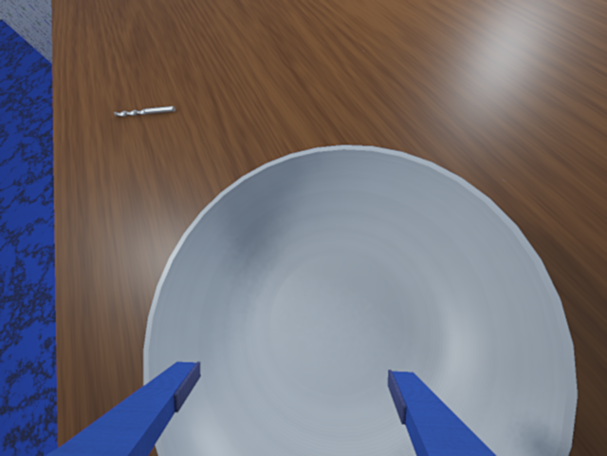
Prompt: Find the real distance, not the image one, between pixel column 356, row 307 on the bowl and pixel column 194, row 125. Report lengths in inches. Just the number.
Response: 9.1

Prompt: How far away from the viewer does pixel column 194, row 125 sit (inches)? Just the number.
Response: 10.9

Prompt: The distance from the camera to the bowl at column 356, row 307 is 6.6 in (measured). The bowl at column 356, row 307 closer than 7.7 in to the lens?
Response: yes

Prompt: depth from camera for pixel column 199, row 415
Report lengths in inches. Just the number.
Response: 5.6

